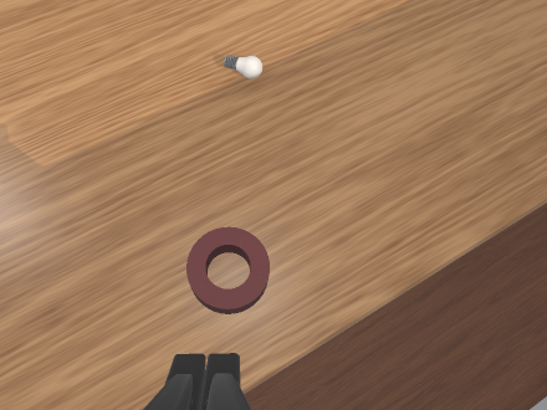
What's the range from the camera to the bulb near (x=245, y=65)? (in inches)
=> 15.5 in
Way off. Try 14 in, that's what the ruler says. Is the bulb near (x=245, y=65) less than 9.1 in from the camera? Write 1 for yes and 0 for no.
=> 0
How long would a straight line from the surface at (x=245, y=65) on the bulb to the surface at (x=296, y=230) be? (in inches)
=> 5.6 in
